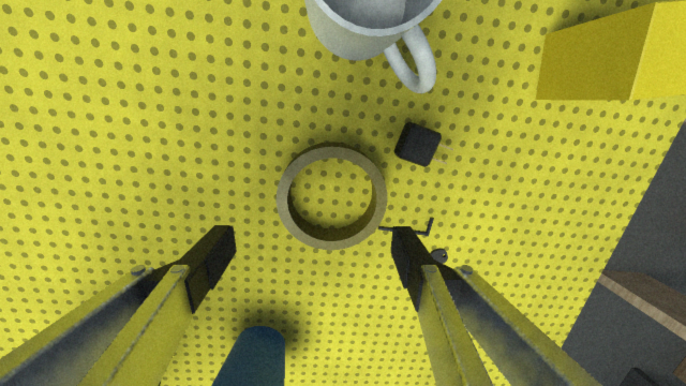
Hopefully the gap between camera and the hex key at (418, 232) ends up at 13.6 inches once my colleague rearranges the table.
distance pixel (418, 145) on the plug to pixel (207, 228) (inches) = 8.2
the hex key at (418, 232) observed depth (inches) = 10.2
